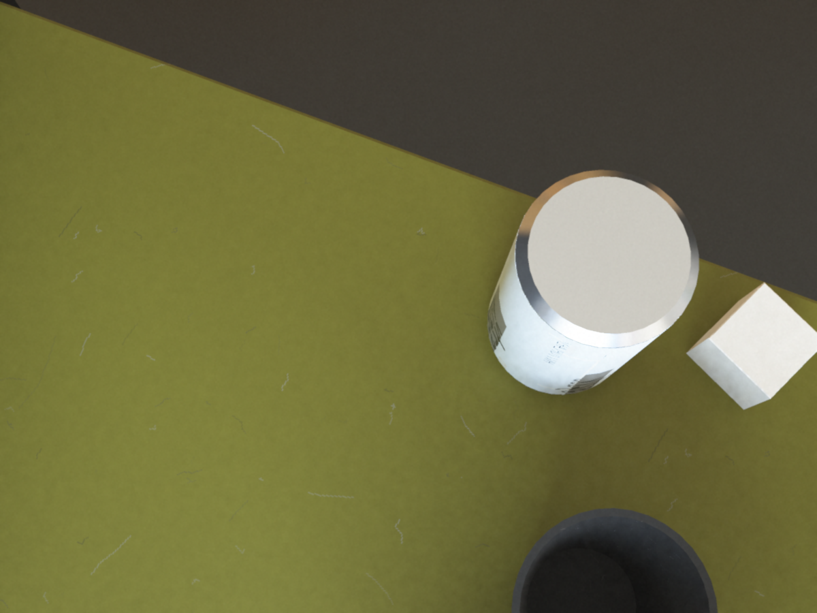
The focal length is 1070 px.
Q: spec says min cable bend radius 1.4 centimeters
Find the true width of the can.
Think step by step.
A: Depth ≈ 38.1 cm
Edges: (528, 210), (641, 348)
Apparent size = √((641 − 528)² + (348 − 210)²) = 178 px
Real size = depth × apparent size ÷ focal length = 38.1 × 178 ÷ 1070 = 6.3 cm
